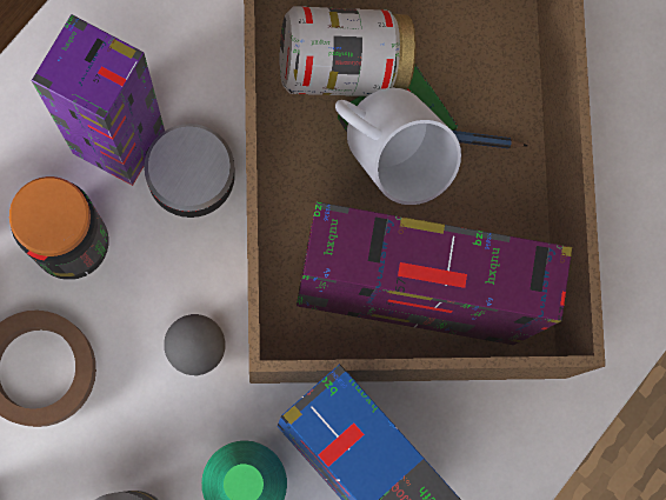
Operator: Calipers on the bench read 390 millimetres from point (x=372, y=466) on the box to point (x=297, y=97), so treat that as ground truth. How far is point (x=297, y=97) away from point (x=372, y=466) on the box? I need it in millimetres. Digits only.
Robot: 390
